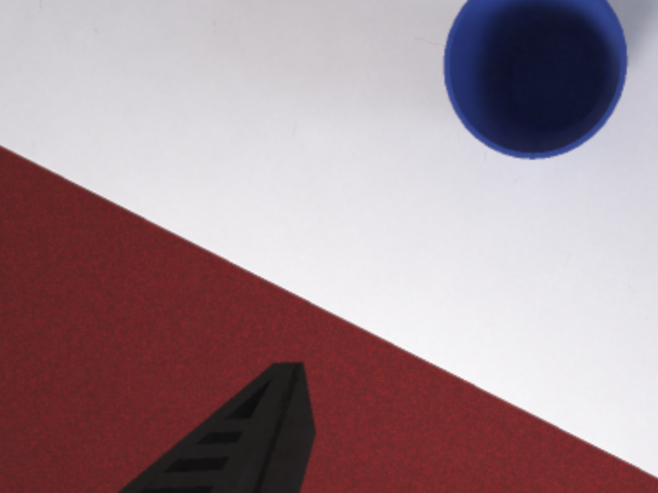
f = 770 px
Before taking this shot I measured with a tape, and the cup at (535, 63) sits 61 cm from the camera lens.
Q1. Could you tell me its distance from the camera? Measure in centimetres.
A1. 61 cm

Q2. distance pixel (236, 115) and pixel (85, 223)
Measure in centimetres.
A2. approximately 162 cm

